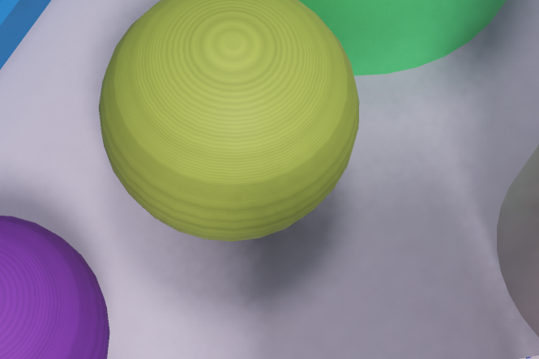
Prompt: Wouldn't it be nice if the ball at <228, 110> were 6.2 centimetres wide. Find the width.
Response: 6.4 centimetres

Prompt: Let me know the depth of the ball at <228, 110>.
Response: 22.9 centimetres

